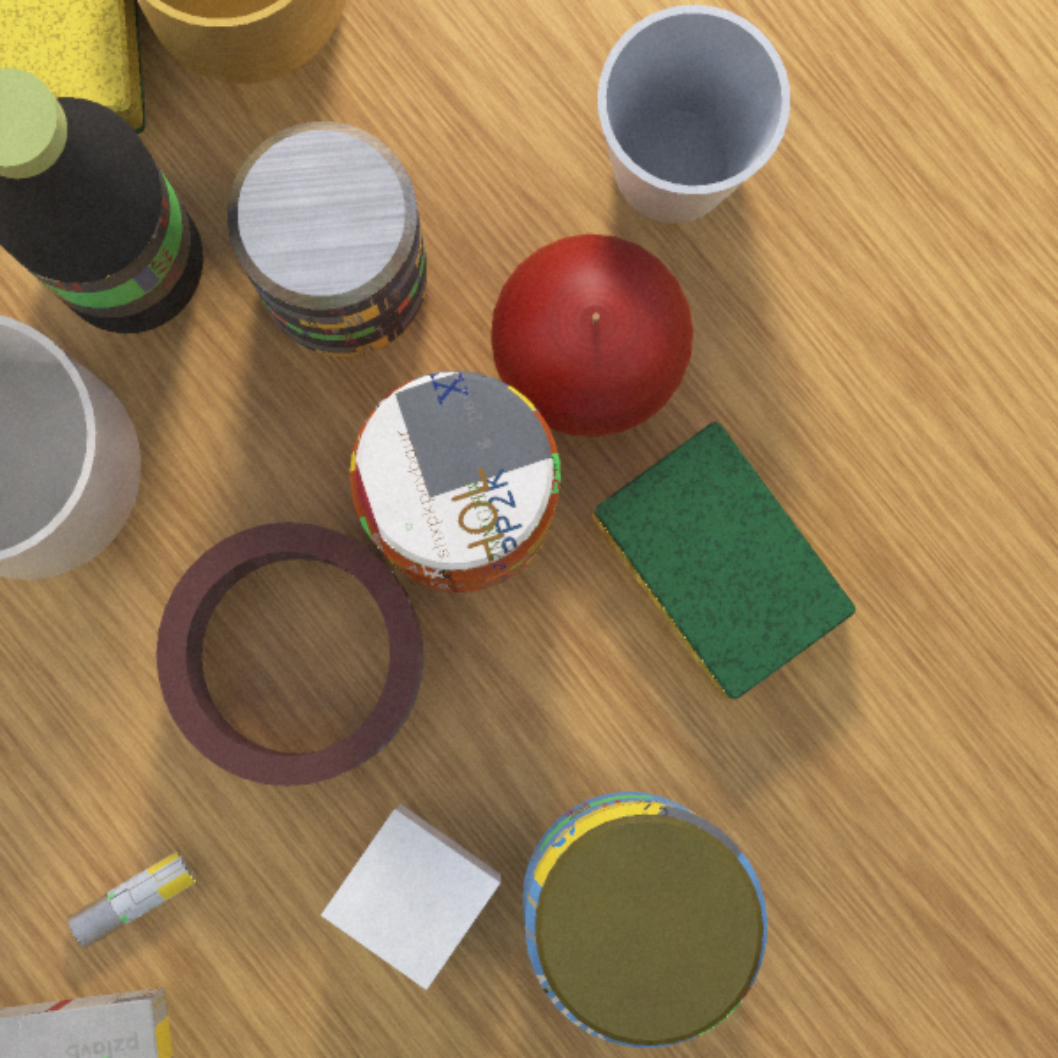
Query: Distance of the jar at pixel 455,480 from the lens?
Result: 822 millimeters
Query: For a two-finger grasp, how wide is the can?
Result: 64 millimeters
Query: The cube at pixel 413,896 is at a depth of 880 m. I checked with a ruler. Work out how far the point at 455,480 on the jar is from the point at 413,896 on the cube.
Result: 165 millimeters
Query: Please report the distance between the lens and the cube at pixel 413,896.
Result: That 880 m doesn't fit this picture. I'd estimate 884 millimeters.
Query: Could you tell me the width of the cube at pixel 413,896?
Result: 47 millimeters
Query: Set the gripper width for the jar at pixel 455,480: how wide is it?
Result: 71 millimeters
